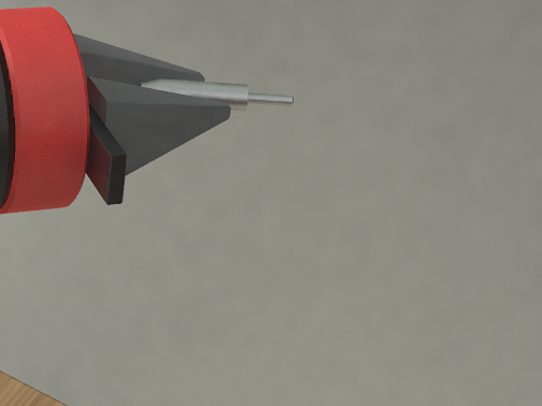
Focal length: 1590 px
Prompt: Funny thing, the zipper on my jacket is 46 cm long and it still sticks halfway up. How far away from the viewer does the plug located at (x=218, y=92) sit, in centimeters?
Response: Approximately 58.9 cm.

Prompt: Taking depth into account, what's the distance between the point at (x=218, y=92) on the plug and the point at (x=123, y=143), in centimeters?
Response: Somewhere around 5.3 cm.

